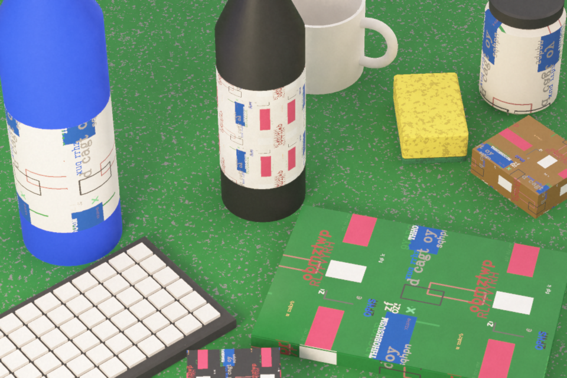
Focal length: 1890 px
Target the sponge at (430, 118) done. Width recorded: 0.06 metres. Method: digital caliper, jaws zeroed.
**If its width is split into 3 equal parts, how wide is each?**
It works out to 0.02 metres.

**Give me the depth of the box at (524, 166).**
The depth is 1.59 metres.

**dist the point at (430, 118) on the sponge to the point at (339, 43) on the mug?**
I get 0.11 metres.

